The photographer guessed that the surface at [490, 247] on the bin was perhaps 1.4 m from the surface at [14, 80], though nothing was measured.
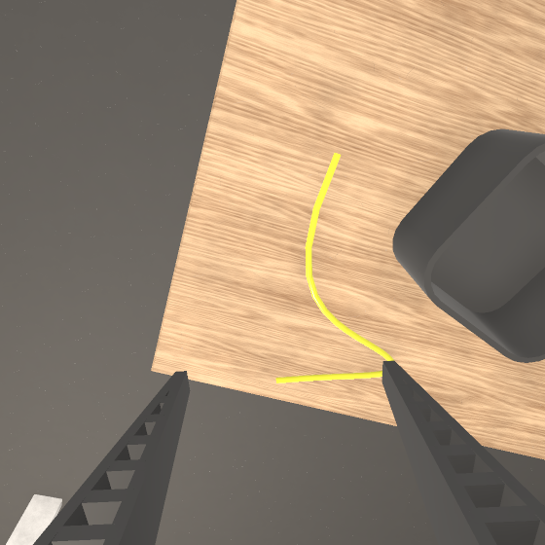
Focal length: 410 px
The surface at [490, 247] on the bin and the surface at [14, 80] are 1.13 m apart.
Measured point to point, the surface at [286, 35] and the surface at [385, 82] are 0.08 m apart.
